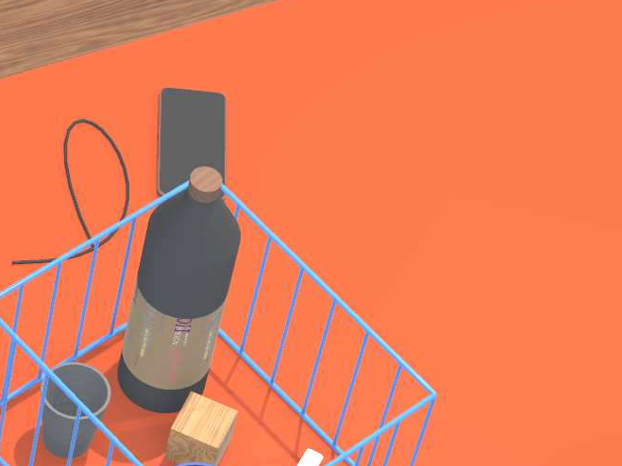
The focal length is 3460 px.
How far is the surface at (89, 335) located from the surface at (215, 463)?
0.7 ft

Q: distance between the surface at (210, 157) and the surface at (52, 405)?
1.3 ft

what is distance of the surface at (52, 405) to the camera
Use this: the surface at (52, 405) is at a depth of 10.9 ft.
10.9 ft

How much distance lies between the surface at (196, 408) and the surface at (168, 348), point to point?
0.2 ft

